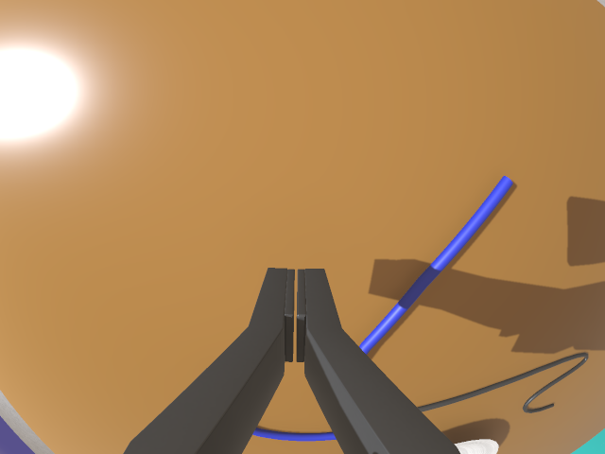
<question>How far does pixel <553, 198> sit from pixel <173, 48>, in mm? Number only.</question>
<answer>204</answer>
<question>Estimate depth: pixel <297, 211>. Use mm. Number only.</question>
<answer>118</answer>
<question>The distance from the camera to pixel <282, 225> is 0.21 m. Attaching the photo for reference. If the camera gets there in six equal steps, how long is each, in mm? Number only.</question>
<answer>35</answer>
